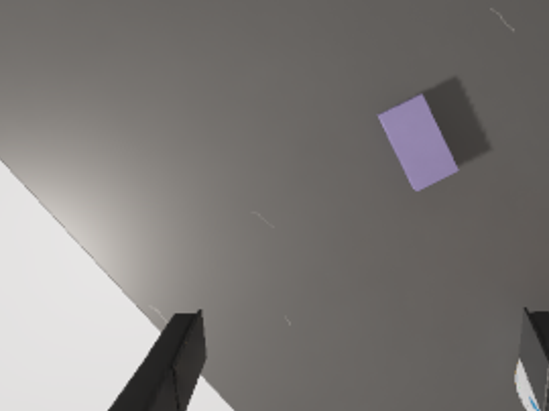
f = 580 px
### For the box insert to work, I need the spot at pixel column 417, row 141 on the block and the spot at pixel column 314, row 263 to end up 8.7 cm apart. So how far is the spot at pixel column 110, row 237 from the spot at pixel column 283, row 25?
about 20.1 cm

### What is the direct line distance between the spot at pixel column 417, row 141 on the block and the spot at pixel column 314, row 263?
about 12.2 cm

